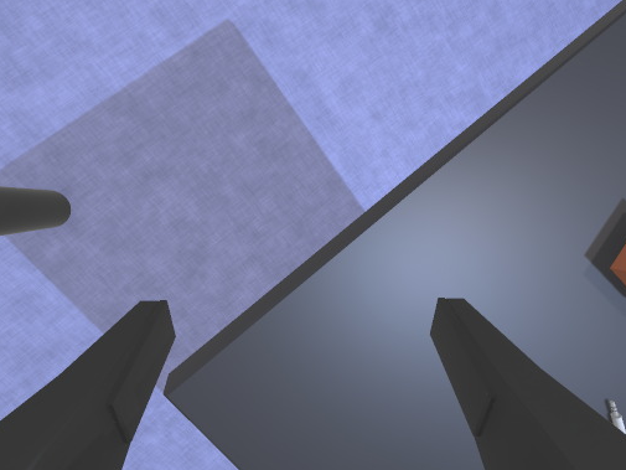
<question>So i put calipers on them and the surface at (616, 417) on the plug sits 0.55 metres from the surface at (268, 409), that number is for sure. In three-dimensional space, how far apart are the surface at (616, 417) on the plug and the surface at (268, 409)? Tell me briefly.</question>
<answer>It comes to 0.55 metres.</answer>
